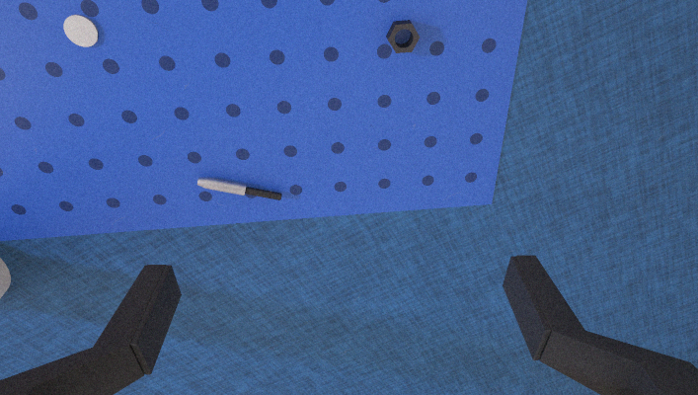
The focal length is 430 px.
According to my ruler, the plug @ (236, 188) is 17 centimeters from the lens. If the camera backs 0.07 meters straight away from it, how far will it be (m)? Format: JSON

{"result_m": 0.24}

